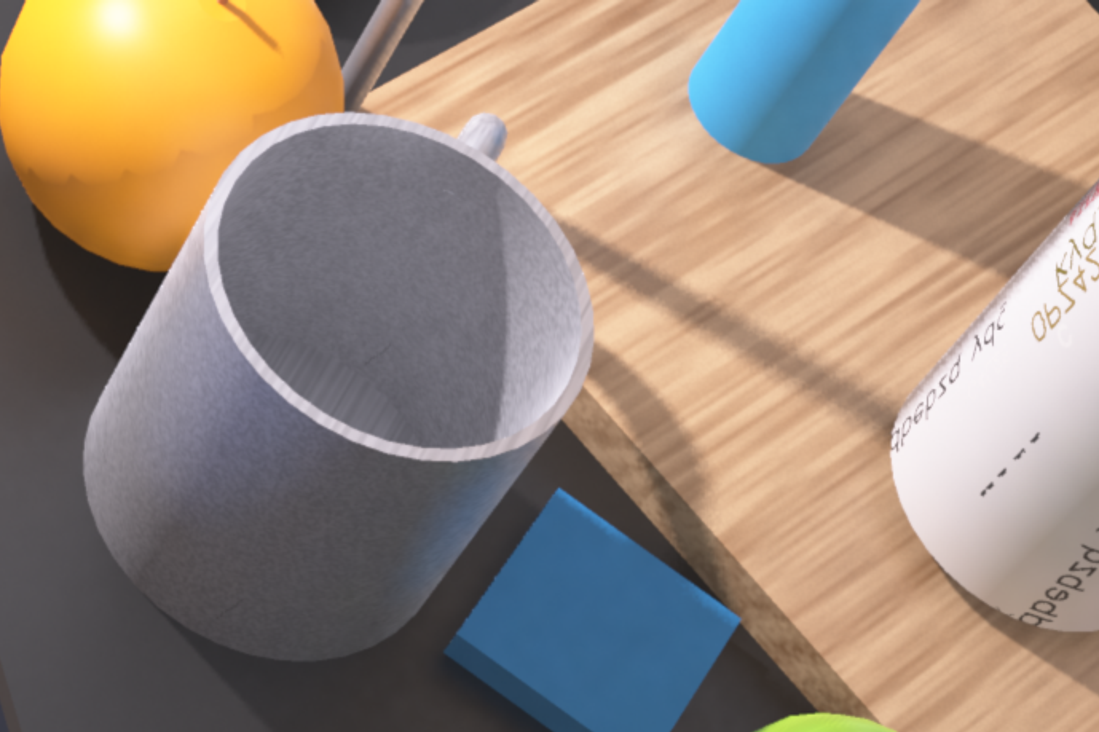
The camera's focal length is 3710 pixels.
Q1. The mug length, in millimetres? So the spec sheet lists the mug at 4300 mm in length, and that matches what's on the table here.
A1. I think there's been a mix-up: it looks like 129 mm, not 4300 mm.

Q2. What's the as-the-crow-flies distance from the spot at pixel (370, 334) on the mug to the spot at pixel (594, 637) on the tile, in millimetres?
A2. 87 mm

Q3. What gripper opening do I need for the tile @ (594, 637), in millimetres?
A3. 52 mm

